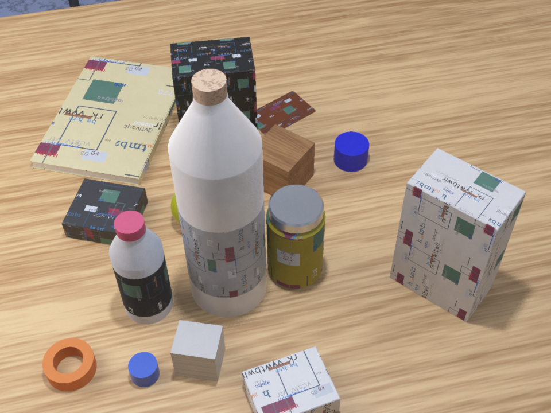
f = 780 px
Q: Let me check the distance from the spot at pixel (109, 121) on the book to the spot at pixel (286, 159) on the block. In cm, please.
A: It's about 27.2 cm.
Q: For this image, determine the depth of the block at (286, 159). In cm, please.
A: Roughly 94.9 cm.
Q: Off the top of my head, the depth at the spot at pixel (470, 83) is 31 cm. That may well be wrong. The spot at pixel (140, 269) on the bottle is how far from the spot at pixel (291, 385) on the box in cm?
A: About 19.4 cm apart.
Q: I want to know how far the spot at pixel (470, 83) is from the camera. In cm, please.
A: 112.6 cm or so.
